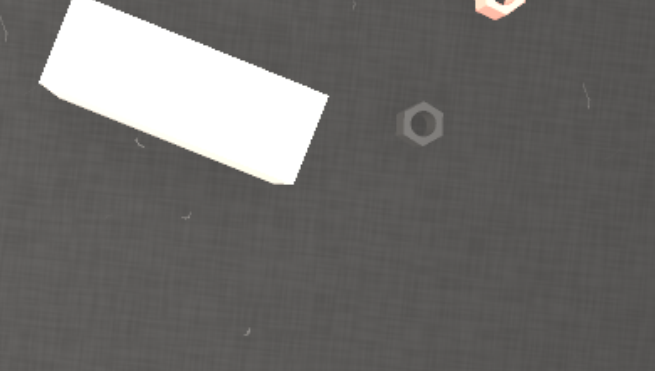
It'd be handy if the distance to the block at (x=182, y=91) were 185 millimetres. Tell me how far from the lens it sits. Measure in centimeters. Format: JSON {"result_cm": 23.6}
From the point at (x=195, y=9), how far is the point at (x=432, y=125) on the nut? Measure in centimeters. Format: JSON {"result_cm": 13.2}
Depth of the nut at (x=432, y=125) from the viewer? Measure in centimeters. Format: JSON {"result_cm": 30.9}
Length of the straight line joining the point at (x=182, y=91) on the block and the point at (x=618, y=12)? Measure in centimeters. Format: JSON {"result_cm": 23.6}
